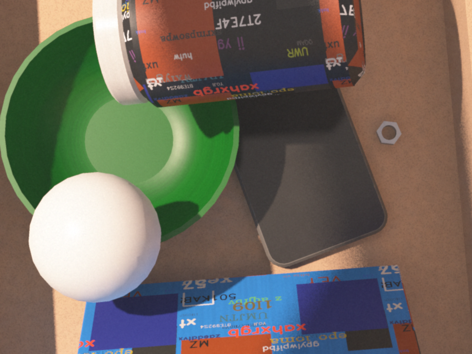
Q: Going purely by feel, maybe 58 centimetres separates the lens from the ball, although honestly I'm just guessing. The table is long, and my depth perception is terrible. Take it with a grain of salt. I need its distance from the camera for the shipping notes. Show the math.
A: Actual size: about 6.5 cm
Edges: (48, 283), (141, 190)
Size in pixels = sqrt((141 - 48)^2 + (283 - 190)^2) = 132 px
Focal length: about 1180 px
Depth = focal length * actual size / size in pixels = 1180 * 6.5 / 132 = 58.1 cm
